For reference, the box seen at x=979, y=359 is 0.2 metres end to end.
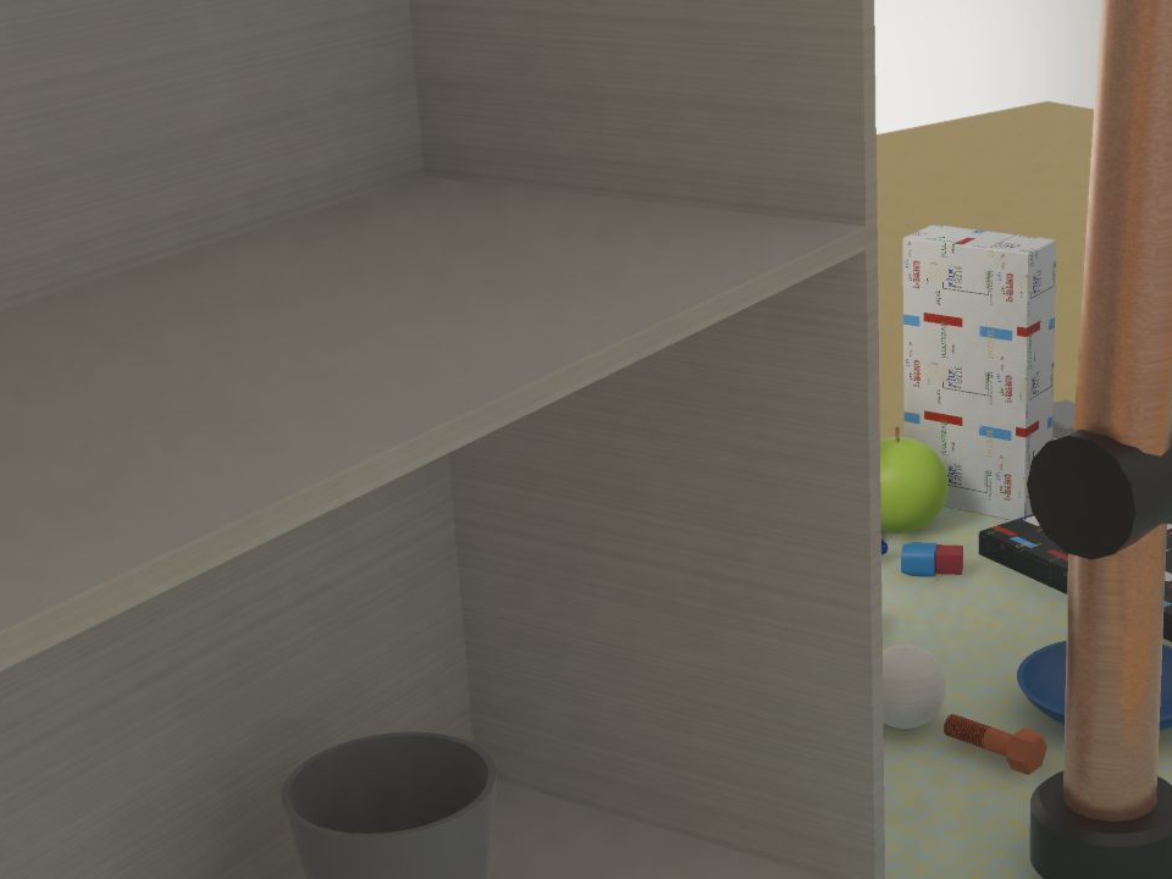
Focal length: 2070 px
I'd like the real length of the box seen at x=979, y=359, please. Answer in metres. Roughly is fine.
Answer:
0.2 metres.
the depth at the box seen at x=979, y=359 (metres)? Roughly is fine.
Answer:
1.4 metres.
